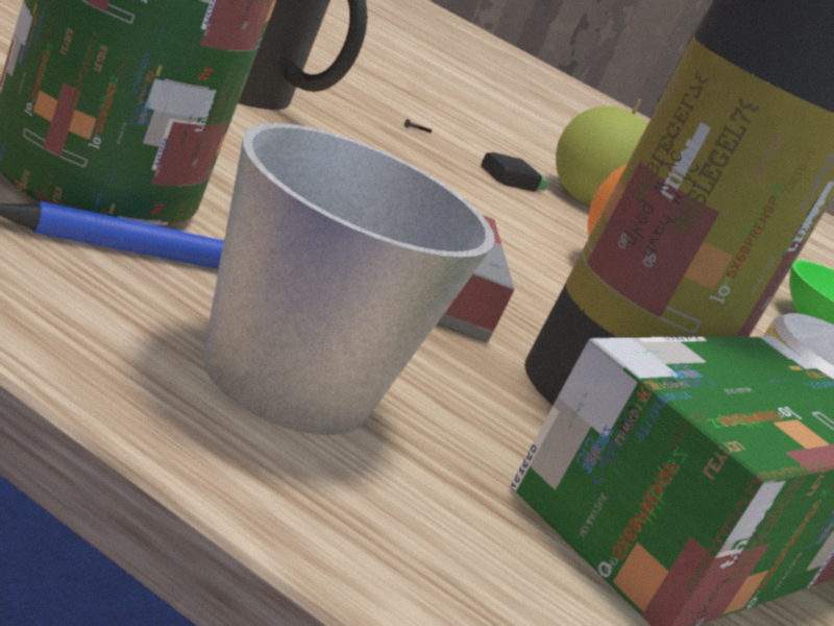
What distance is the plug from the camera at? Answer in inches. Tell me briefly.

Estimated at 28.7 inches.

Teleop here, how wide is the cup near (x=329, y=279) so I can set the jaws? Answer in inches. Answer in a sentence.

It's about 2.8 inches across.

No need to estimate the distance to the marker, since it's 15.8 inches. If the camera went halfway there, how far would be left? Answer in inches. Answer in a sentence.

Going by the figure you gave, it's 7.9 inches.

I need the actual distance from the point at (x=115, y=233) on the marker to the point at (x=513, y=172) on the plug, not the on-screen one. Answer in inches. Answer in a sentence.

It comes to 12.9 inches.

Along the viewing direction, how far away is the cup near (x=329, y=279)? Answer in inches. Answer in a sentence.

The depth is 12.7 inches.

